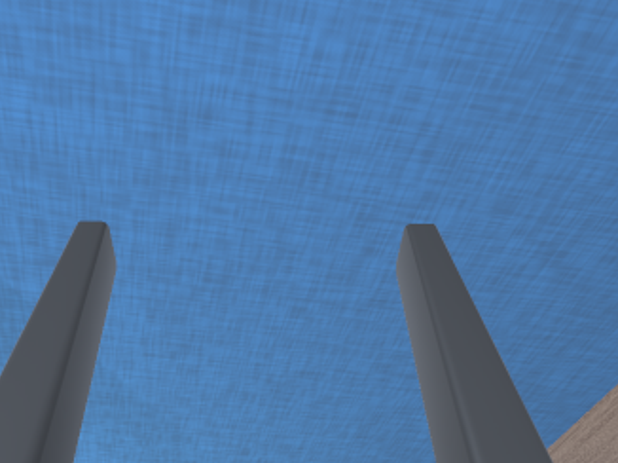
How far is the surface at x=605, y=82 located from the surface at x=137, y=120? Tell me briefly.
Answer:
Close to 310 mm.
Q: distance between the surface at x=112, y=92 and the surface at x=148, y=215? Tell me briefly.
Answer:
approx 117 mm
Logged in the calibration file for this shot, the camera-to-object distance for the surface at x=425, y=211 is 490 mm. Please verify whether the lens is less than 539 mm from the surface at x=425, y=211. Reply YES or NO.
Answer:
YES.
